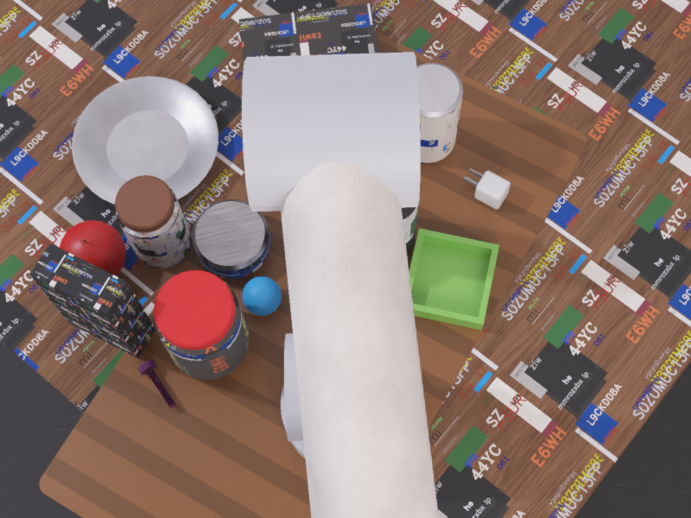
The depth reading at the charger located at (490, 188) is 1.296 meters.
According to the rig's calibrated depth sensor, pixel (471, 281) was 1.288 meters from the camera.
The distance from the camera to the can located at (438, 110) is 1.23 meters.
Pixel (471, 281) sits 1.288 meters from the camera.
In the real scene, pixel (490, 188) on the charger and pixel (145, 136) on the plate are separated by 0.406 meters, point to point.
